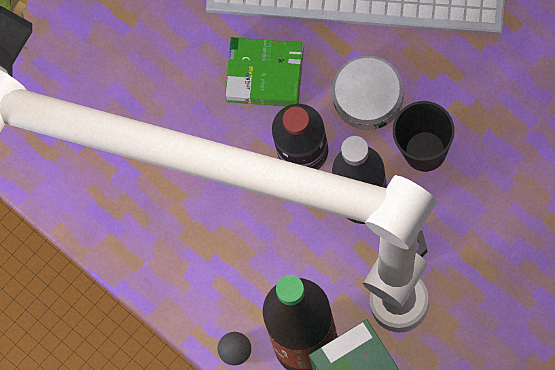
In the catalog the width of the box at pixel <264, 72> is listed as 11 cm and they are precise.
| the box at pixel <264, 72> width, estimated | 11 cm |
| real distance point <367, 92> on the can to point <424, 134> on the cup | 11 cm |
